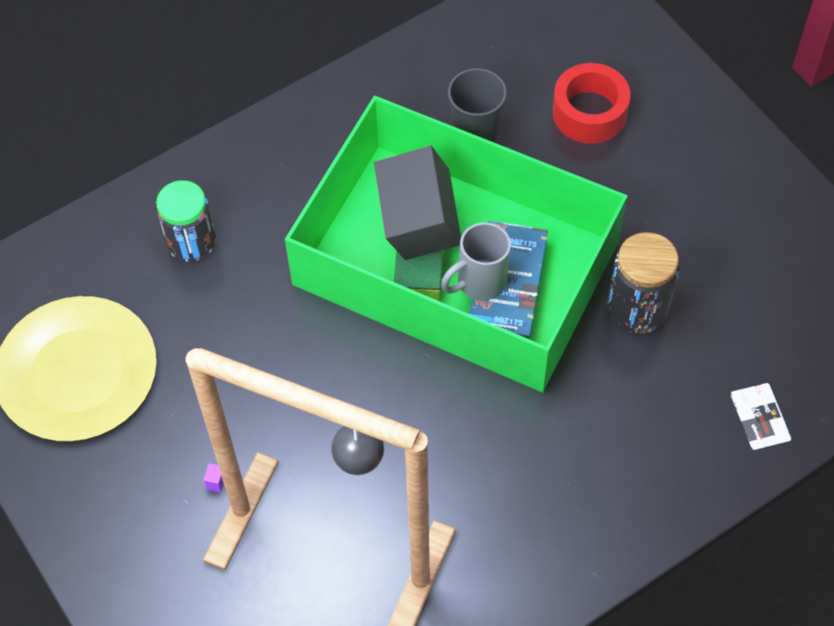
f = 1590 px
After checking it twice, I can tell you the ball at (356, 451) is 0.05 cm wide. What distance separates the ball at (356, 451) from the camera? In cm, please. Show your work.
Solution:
0.05 cm can't be right, so I'll go by the picture.
Actual span ~ 5.4 cm
Endpoints: (332, 444), (380, 462)
Apparent span = sqrt((380 - 332)**2 + (462 - 444)**2) = 51 px
Depth = focal length * actual span / apparent span = 1590 * 5.4 / 51 = 168.4 cm
